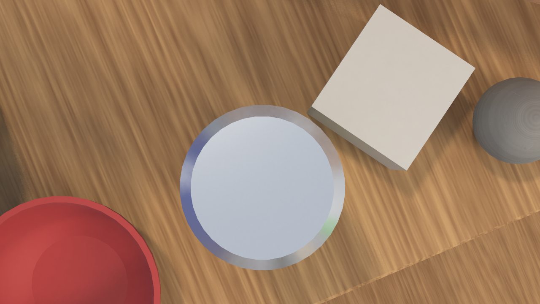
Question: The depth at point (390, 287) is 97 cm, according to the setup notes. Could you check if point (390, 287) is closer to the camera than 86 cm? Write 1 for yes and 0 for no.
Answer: 0

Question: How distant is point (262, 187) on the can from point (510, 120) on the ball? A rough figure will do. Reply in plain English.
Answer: The direct distance between point (510, 120) on the ball and point (262, 187) on the can works out to 15 cm.

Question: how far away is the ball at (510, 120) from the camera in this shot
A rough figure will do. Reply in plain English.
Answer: In camera coordinates, the ball at (510, 120) has a depth of 28 cm.

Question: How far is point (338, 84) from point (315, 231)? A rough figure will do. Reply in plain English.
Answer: A straight line from point (338, 84) to point (315, 231) would be 11 cm long.

